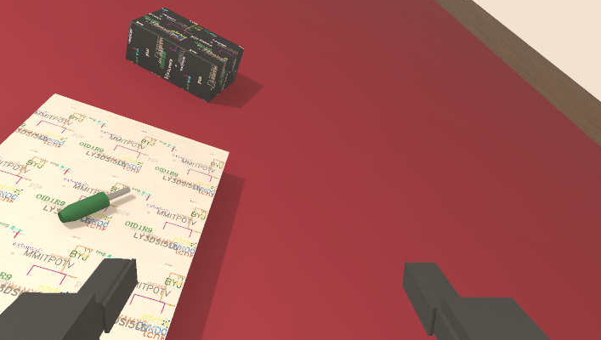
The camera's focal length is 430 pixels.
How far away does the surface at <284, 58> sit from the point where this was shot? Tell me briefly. Along the camera's viewing axis, the surface at <284, 58> is 23.3 inches out.
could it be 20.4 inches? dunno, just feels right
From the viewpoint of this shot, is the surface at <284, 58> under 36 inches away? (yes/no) Yes
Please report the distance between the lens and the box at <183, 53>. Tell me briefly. Along the camera's viewing axis, the box at <183, 53> is 17 inches out.
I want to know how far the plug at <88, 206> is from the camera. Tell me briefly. The plug at <88, 206> is at a depth of 10.5 inches.
